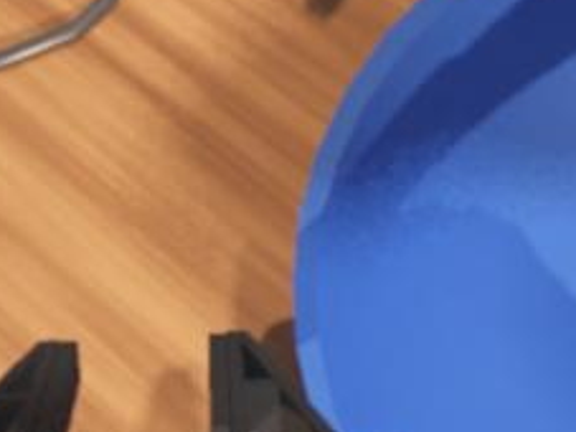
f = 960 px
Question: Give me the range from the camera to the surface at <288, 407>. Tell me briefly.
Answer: 111 millimetres.

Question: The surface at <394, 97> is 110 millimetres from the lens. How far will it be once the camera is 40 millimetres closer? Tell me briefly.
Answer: That would be 70 millimetres.

